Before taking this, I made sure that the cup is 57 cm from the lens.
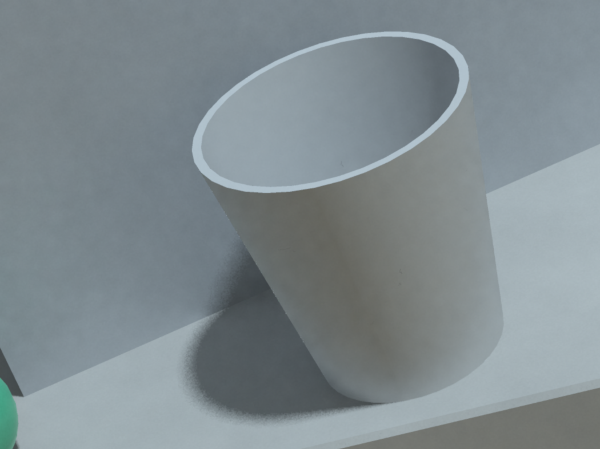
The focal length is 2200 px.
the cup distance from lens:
57 cm
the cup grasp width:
6.8 cm
